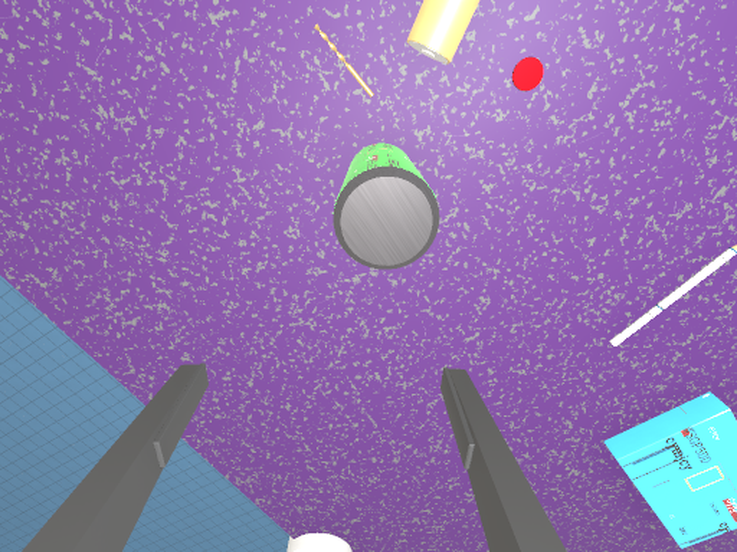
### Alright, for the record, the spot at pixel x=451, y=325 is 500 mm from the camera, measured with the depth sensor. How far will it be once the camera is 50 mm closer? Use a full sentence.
Going by the figure you gave, it's 450 mm.

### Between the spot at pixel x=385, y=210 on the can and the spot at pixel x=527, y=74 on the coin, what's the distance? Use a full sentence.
The straight-line distance between the spot at pixel x=385, y=210 on the can and the spot at pixel x=527, y=74 on the coin is 252 mm.

